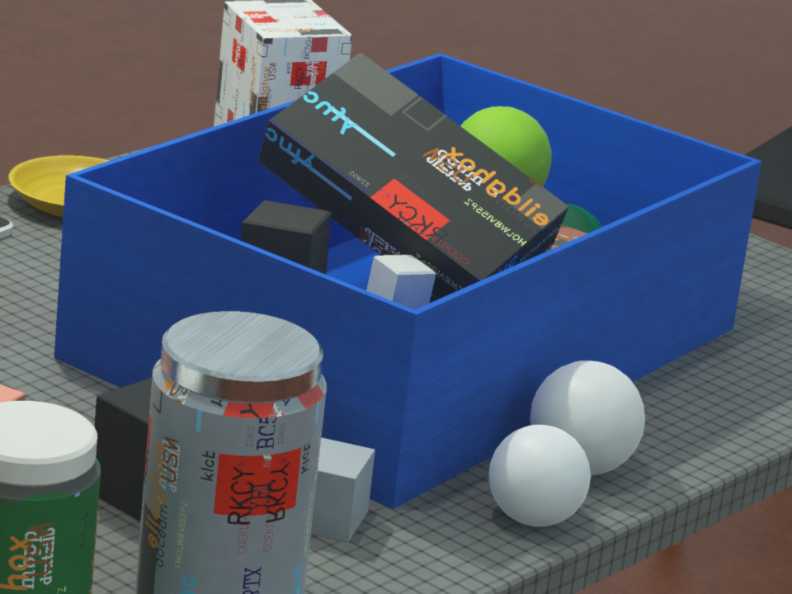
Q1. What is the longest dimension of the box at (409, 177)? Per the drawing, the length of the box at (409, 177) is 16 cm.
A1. 16 cm.

